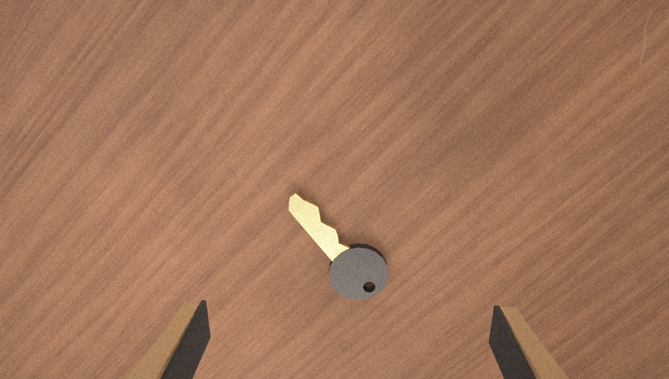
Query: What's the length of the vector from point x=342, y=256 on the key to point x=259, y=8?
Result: about 3 inches
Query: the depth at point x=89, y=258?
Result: about 5.7 inches
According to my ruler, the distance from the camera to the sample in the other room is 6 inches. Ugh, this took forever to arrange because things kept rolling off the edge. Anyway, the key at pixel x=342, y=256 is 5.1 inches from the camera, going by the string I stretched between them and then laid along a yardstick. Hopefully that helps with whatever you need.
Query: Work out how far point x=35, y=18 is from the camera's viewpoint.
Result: about 4.4 inches
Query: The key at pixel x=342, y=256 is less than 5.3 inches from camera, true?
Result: yes
